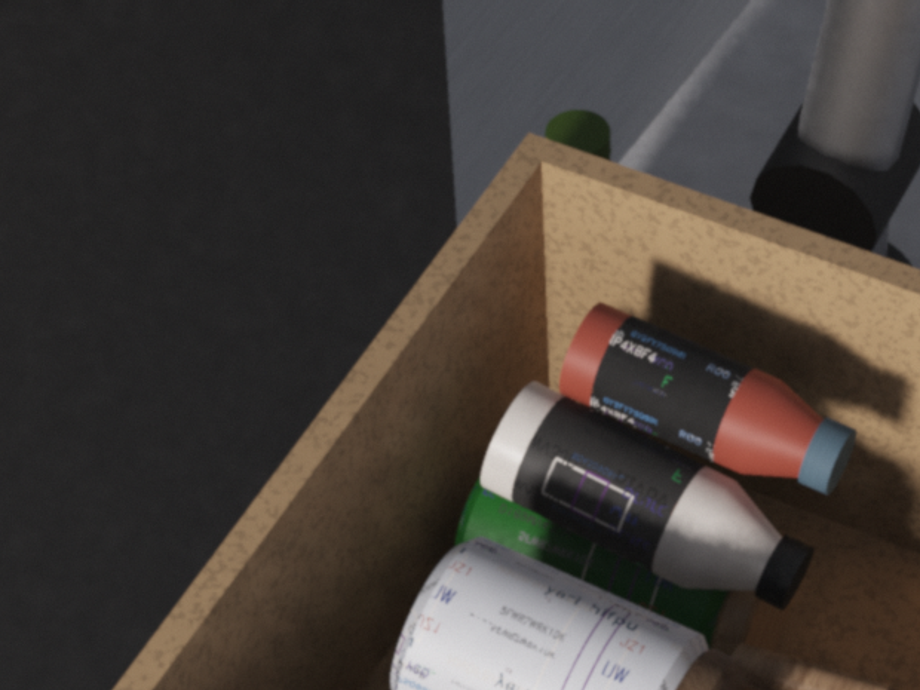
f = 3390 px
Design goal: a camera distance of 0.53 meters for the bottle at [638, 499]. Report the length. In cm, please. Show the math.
Depth ≈ 142.4 cm
Opposite edges: (499, 429), (802, 580)
Apparent span = √((802 - 499)² + (580 - 429)²) = 339 px
Actual span = depth · apparent span / focal length = 142.4 · 339 / 3390 = 14.2 cm
